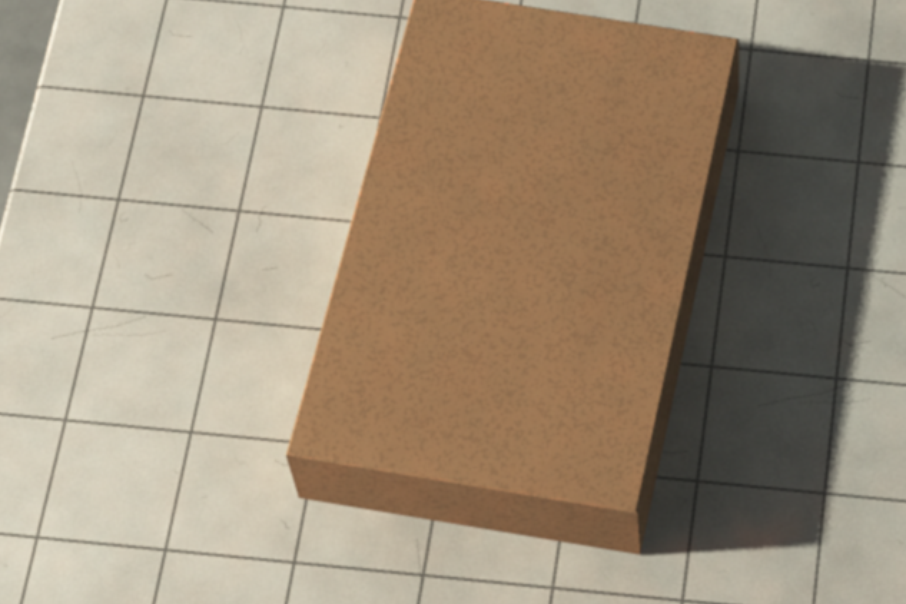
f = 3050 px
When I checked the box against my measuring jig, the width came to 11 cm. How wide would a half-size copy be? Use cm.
That comes to 5.5 cm.
